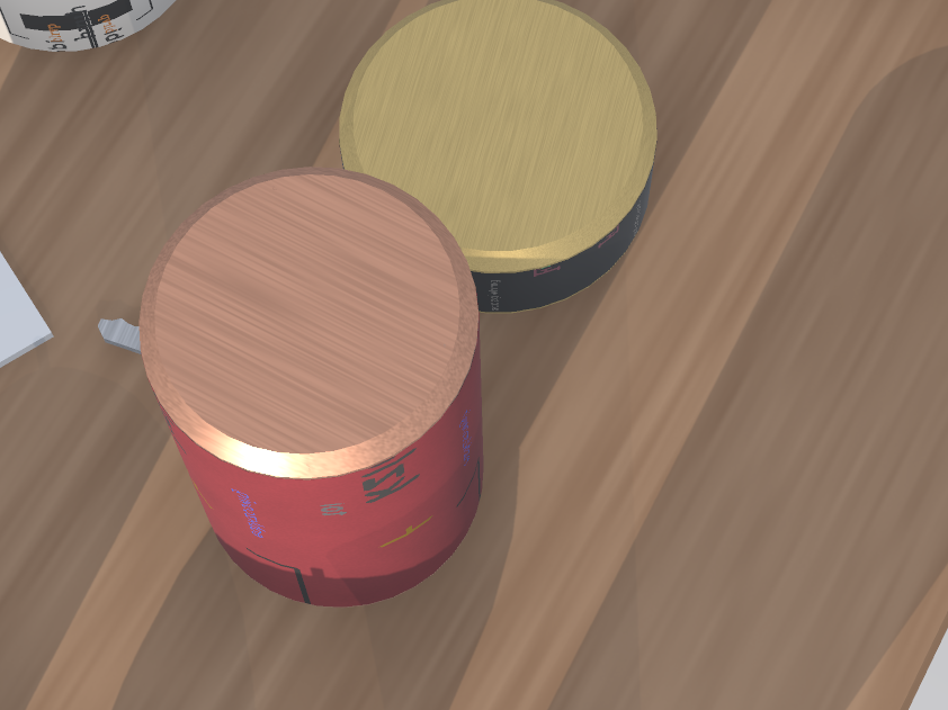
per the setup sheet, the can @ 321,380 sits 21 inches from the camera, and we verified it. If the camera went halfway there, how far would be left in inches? 10.5 inches
